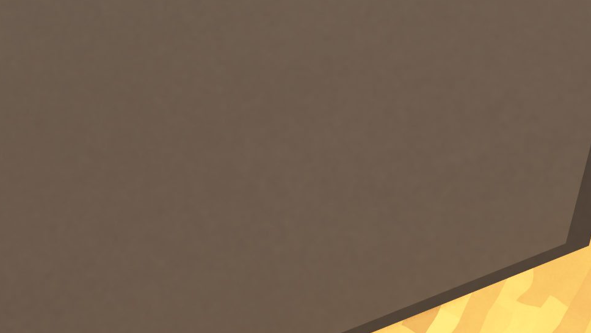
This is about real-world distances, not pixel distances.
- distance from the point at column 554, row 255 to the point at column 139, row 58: 22.5 cm
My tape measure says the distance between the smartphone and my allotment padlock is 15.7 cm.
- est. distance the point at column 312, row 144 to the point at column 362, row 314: 11.8 cm
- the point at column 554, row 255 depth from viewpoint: 57 cm
